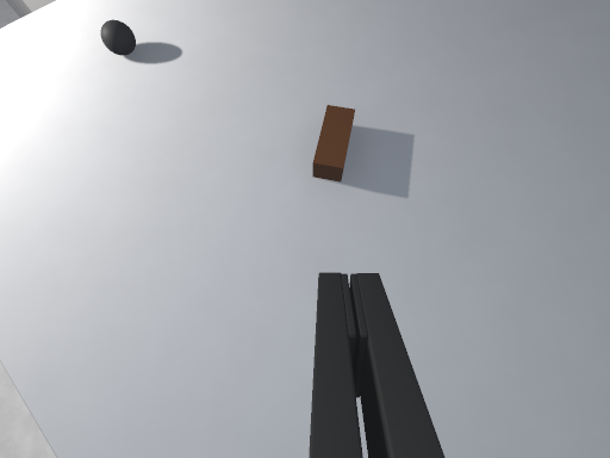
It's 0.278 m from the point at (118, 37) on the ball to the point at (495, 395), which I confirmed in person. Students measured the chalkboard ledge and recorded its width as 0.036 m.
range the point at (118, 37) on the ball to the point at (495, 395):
0.278 m
